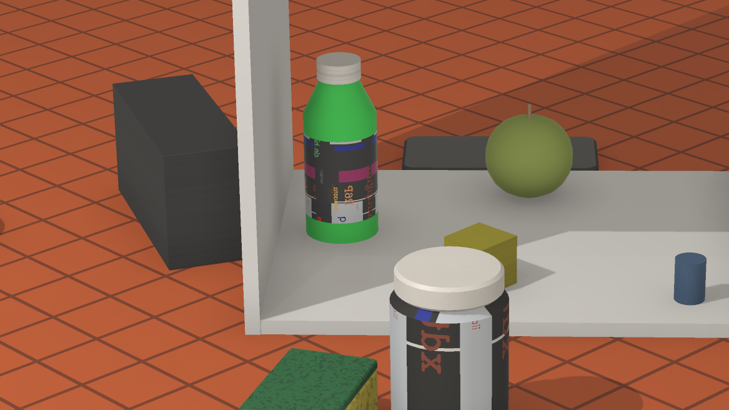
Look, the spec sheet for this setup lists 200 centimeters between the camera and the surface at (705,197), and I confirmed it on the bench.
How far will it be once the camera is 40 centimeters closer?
160 centimeters
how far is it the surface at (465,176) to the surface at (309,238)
18 centimeters
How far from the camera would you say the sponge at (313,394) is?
162 centimeters
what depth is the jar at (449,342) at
159 centimeters
